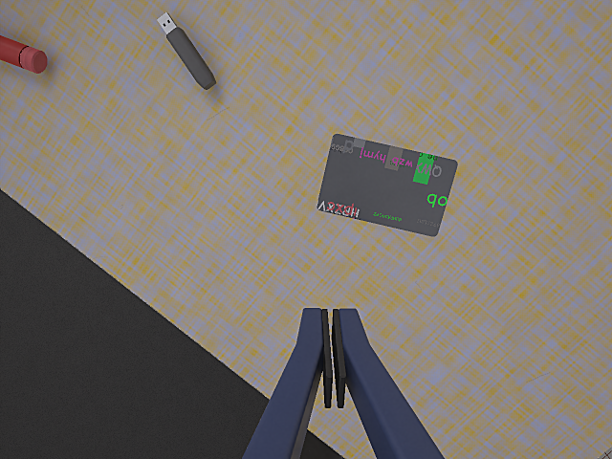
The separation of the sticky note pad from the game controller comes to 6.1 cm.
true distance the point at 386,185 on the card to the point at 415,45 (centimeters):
9.1
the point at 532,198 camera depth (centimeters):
29.7
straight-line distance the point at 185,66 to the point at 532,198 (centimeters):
25
